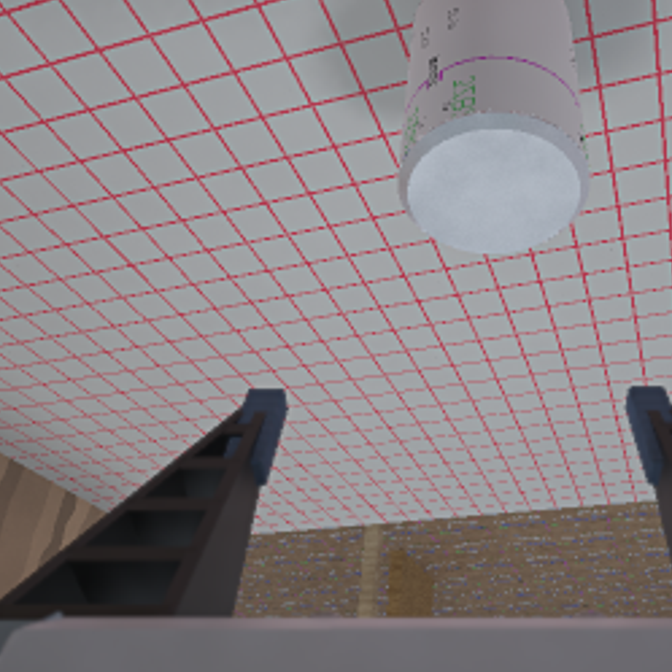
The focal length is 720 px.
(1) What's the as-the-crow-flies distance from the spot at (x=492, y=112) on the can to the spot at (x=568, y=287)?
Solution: Roughly 26 centimetres in a straight line.
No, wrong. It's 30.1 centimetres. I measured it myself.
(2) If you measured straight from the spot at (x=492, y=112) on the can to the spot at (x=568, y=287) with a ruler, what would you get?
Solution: It comes to 30.1 centimetres.
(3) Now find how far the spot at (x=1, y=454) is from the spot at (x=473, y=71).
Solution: I get 80.9 centimetres.
